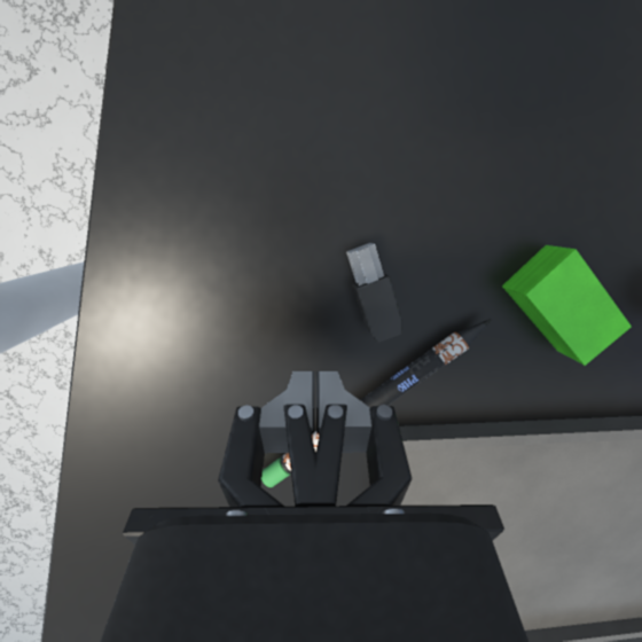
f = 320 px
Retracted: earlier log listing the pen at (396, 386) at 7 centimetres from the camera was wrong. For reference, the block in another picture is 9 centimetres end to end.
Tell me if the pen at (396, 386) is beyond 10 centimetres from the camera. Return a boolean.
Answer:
True
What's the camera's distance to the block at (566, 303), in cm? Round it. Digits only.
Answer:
15
